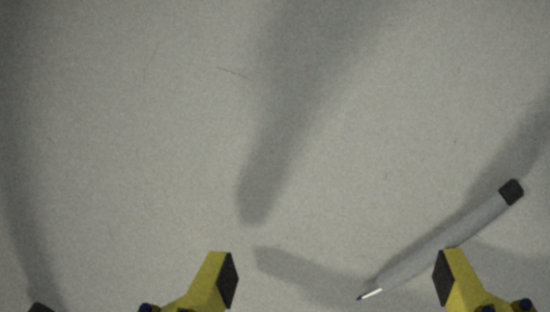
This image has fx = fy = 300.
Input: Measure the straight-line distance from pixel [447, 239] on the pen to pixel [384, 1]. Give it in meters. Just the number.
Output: 0.09
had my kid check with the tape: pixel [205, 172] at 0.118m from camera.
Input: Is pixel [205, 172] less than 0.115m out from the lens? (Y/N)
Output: N
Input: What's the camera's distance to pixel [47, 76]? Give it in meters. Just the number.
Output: 0.114
